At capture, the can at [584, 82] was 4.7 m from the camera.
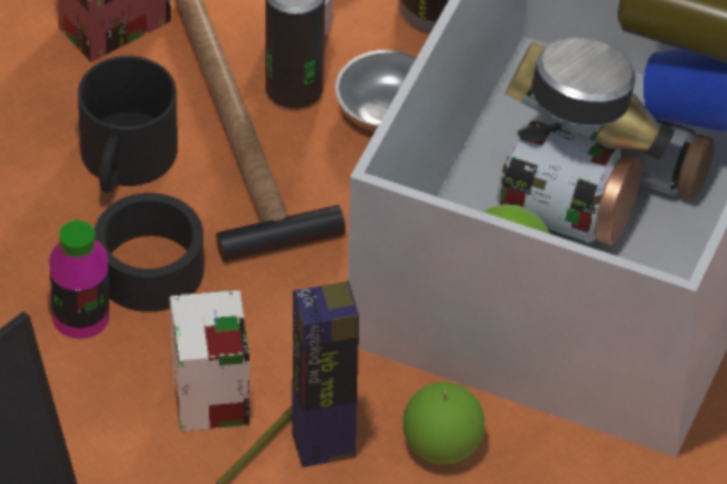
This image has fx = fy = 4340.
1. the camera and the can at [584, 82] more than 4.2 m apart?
yes
